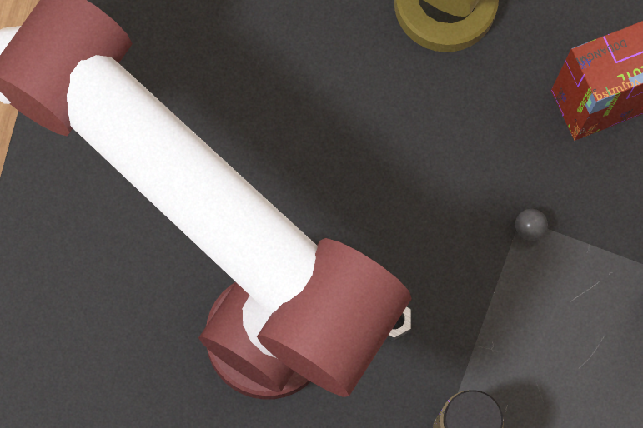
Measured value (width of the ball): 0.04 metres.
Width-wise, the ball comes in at 0.04 metres.
